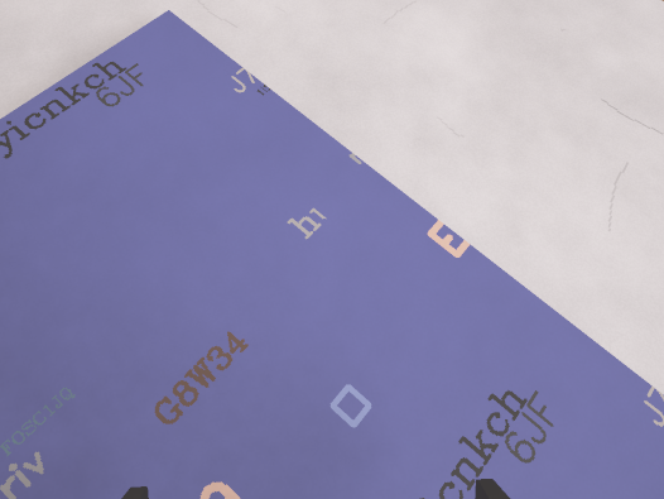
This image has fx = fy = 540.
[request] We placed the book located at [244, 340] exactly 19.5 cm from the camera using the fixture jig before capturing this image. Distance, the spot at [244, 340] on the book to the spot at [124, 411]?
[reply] About 4.6 cm.
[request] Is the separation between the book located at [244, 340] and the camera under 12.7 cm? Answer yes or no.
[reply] No.
